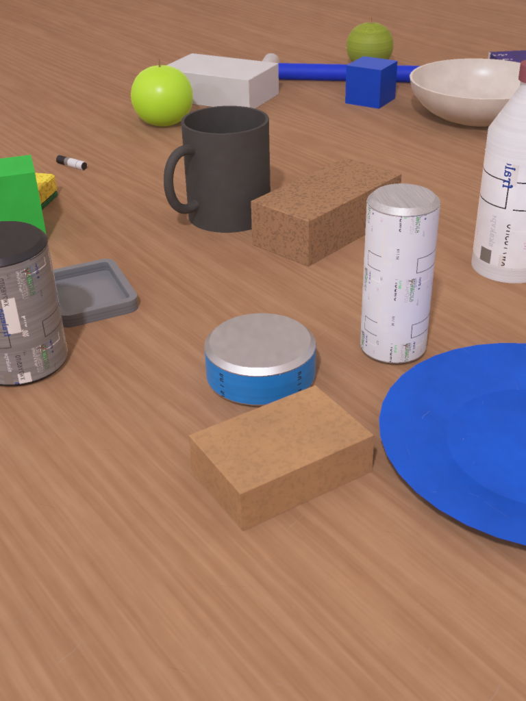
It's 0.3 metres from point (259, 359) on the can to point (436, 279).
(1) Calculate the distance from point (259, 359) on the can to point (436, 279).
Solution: 0.3 metres
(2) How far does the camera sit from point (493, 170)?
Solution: 0.912 metres
